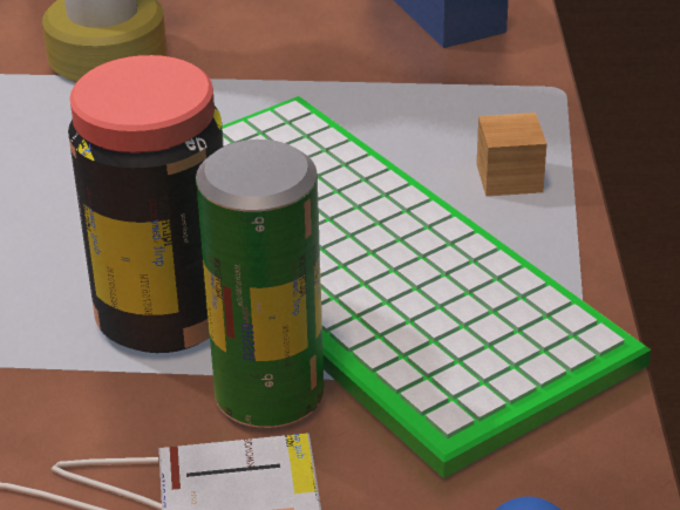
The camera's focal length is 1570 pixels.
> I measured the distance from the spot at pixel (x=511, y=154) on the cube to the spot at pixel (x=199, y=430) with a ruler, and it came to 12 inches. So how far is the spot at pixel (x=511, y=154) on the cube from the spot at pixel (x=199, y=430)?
12 inches
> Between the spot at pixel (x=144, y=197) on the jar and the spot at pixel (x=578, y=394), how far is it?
10.7 inches
